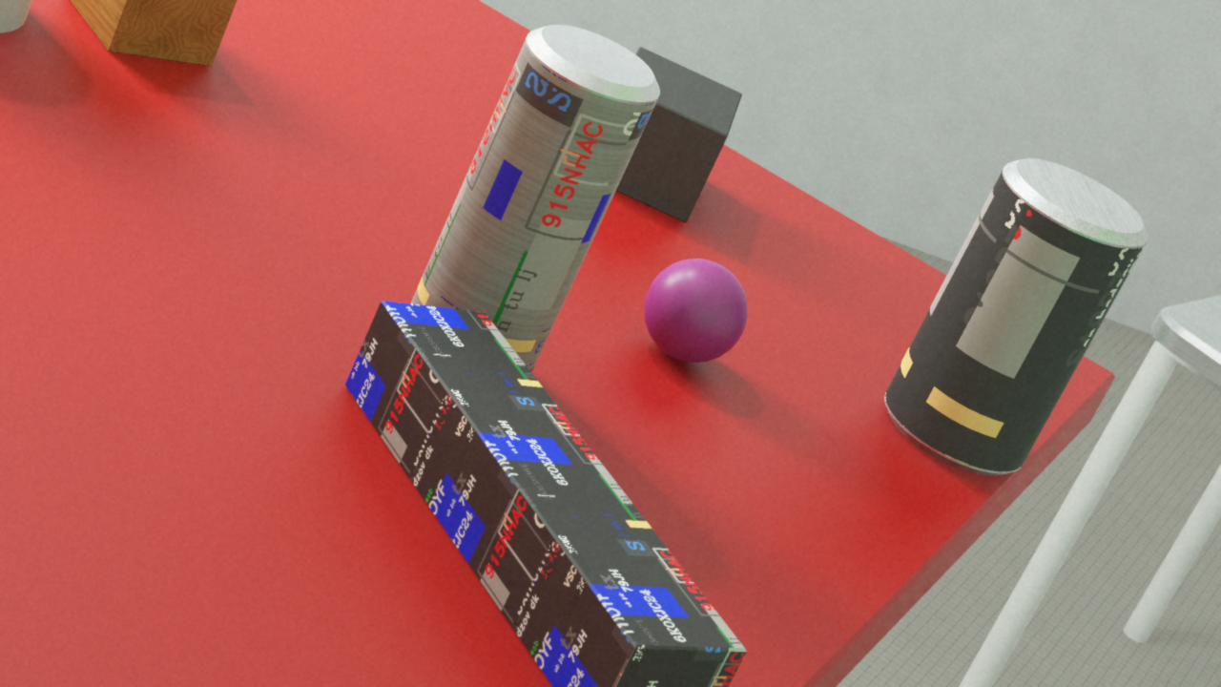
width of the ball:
4.2 cm
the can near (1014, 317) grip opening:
6.5 cm
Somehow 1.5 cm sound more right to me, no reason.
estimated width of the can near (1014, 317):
6.5 cm
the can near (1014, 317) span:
13.4 cm
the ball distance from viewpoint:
113.4 cm
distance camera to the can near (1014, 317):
114.7 cm
